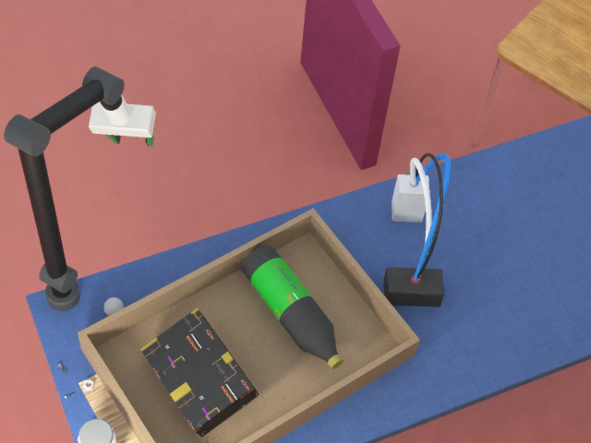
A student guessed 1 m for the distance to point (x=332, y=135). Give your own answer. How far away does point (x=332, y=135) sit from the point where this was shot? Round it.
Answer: 3.6 m.
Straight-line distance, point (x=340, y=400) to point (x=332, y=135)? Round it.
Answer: 1.5 m.
